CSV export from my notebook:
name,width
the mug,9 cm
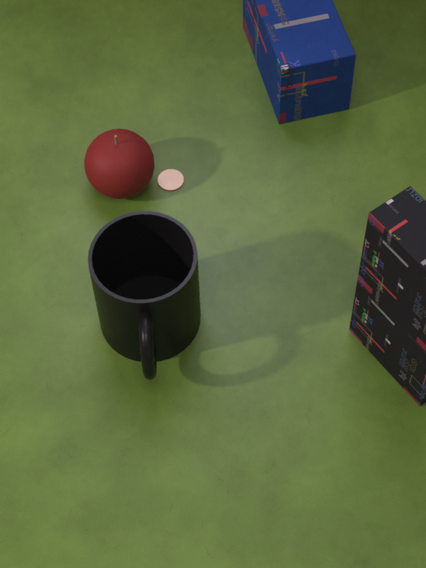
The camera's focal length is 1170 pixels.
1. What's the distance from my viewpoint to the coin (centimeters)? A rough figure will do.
That's 115 cm.
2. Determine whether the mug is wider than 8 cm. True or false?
True.
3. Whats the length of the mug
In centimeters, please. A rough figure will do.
14 cm.
